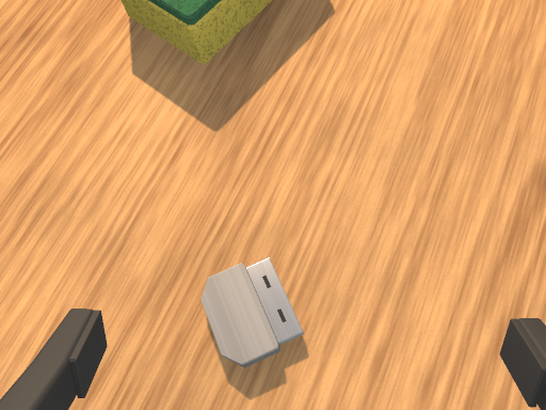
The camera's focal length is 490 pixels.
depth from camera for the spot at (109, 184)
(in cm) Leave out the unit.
23.4

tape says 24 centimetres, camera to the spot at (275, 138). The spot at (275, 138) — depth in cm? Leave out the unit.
24

